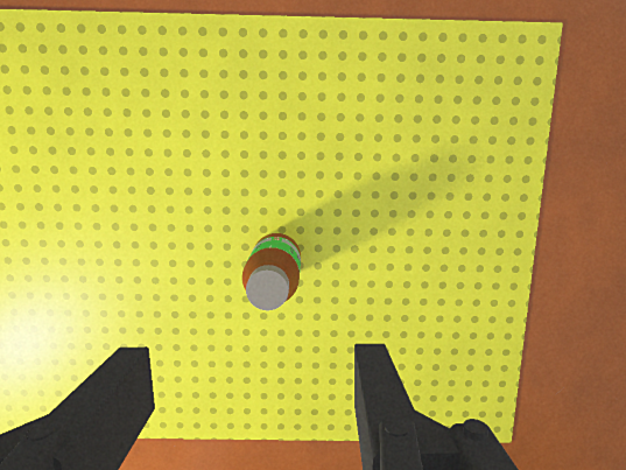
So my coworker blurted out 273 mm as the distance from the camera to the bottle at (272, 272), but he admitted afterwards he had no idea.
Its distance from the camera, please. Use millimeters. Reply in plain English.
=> Relative to the camera, the bottle at (272, 272) sits at a depth of 314 mm.
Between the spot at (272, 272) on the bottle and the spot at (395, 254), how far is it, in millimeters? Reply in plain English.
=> The 3D distance between the spot at (272, 272) on the bottle and the spot at (395, 254) comes to 139 mm.
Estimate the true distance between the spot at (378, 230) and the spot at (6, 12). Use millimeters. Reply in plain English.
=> Taking depth into account, the spot at (378, 230) and the spot at (6, 12) are 356 mm apart.
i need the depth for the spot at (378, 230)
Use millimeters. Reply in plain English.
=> Seen from the camera, the spot at (378, 230) lies at a depth of 402 mm.
